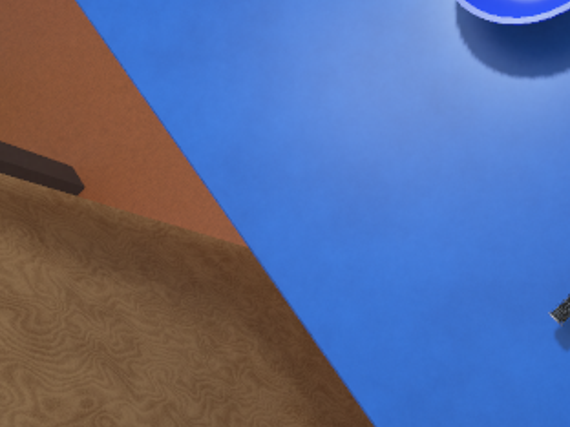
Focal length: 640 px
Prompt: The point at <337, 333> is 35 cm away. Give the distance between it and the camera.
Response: The camera is 35 cm from the point at <337, 333>.

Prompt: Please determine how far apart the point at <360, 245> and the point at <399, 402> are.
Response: I get 8.9 cm.

